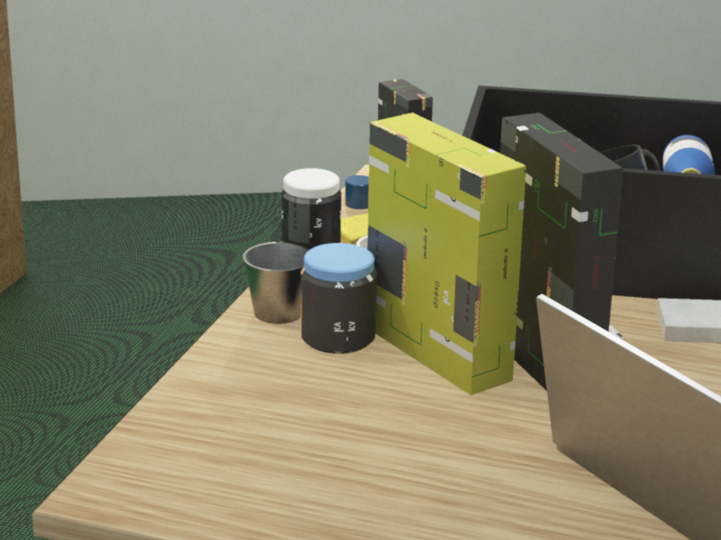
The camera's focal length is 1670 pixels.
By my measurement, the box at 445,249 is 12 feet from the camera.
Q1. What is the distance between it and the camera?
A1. That's 12 feet.

